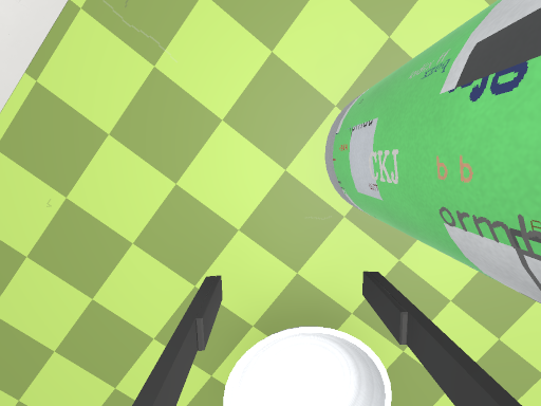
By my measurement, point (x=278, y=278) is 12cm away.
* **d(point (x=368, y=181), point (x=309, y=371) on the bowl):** 10cm
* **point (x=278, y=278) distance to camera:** 12cm
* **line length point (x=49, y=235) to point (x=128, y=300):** 4cm
